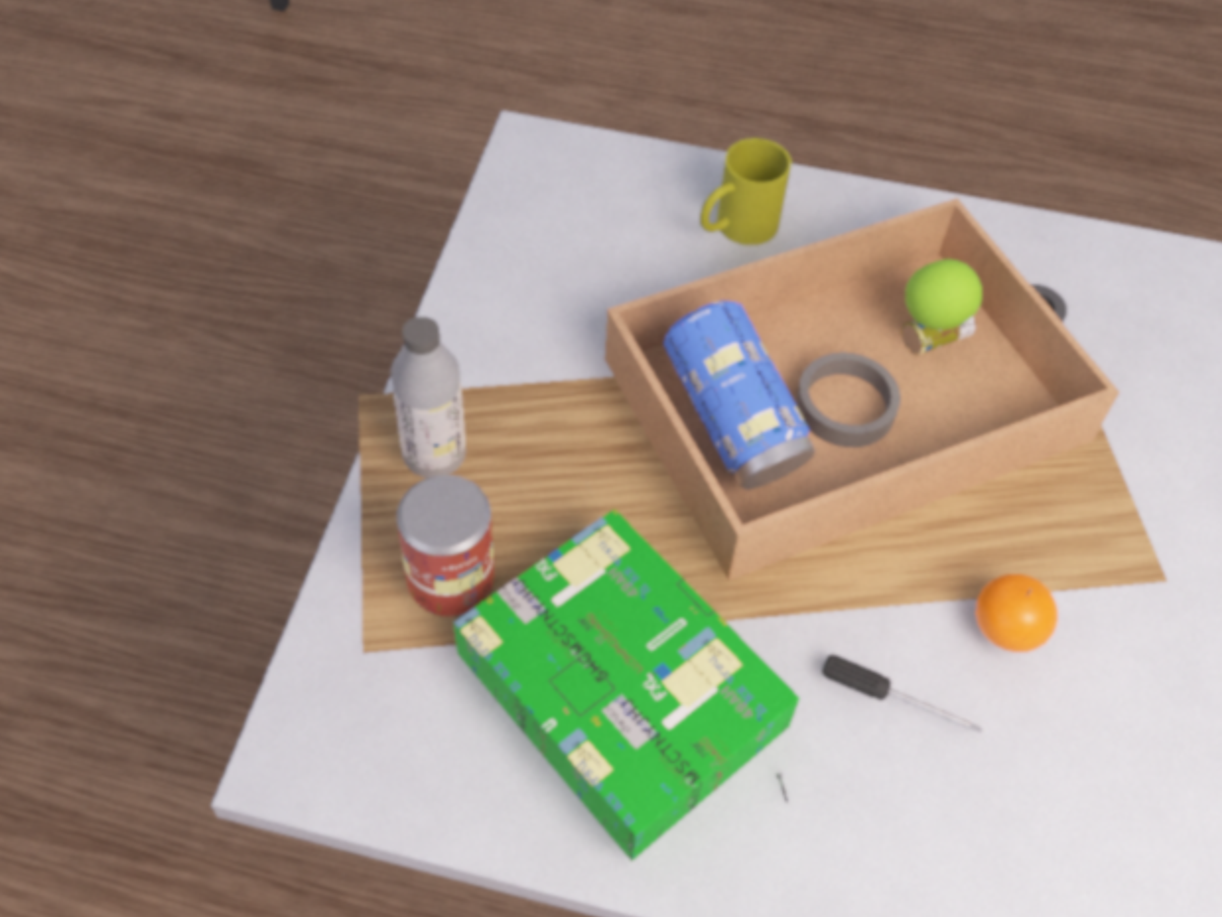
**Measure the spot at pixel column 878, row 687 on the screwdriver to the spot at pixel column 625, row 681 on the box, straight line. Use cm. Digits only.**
20.8

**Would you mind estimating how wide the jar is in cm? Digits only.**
7.4

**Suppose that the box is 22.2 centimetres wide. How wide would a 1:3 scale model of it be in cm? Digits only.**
7.4

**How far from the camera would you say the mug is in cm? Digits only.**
135.3

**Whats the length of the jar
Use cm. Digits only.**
16

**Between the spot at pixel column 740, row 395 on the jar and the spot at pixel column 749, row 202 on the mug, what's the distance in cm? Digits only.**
27.8

